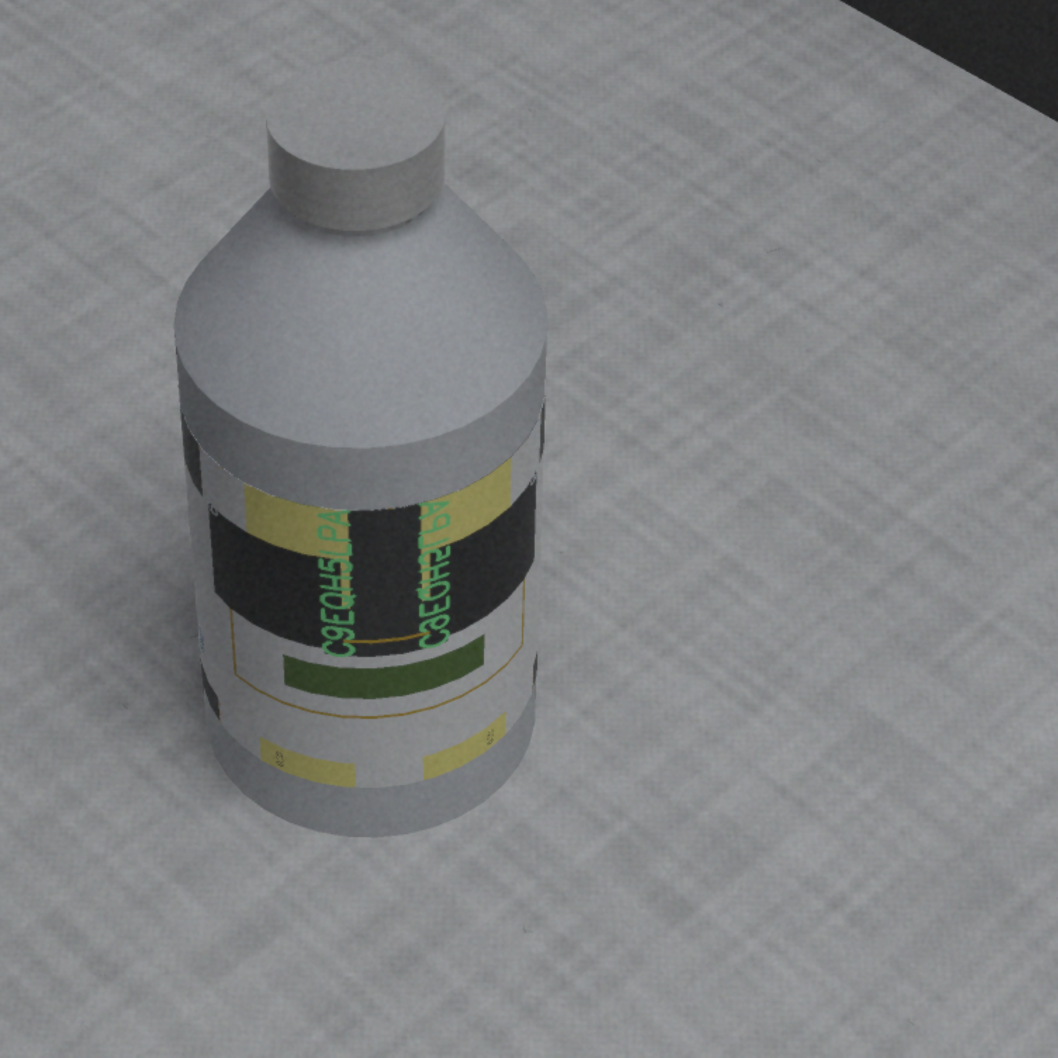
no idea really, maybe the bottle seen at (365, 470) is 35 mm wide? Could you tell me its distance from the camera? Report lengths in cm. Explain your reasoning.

Real size ≈ 6.4 cm
Edges: (183, 448), (543, 448)
Size in pixels = 543 - 183 = 360 px
Focal length ≈ 3030 px
Depth = focal length · real size / size in pixels = 3030 · 6.4 / 360 = 53.9 cm
